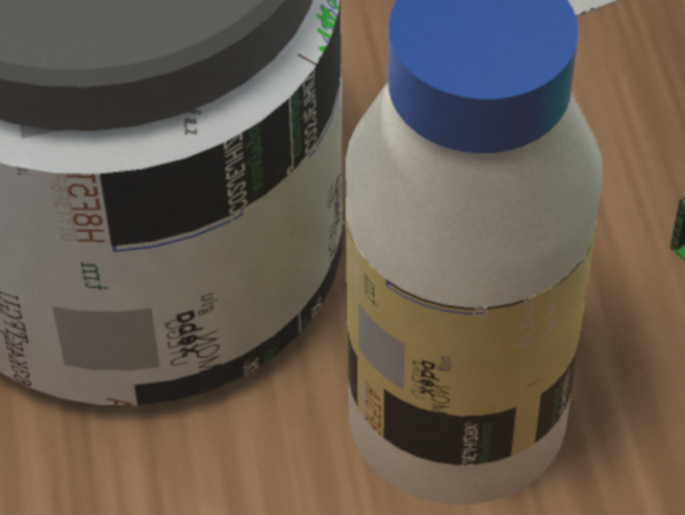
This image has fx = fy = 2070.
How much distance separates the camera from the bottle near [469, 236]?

338 mm

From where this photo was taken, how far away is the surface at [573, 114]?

340 mm

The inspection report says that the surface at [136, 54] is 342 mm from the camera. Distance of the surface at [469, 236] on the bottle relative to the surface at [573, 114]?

27 mm

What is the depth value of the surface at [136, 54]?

342 mm

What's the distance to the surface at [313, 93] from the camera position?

372 mm

